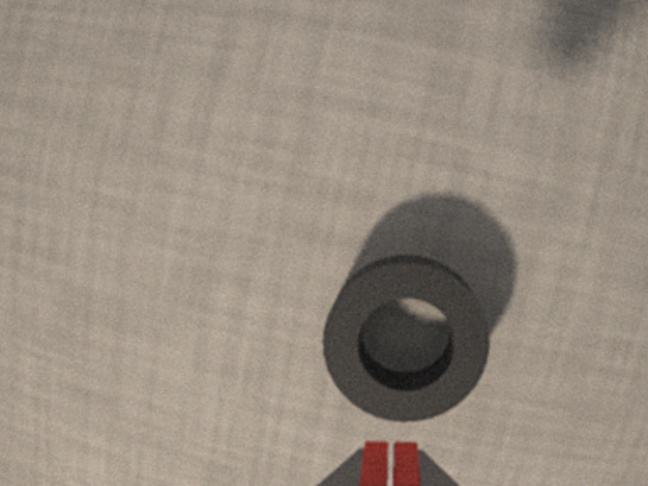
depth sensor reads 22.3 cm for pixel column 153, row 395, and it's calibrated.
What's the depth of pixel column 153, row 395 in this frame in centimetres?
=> 22.3 cm.
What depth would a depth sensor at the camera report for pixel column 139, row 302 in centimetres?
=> Roughly 21.9 cm.
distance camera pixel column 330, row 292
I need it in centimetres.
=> Roughly 20.8 cm.
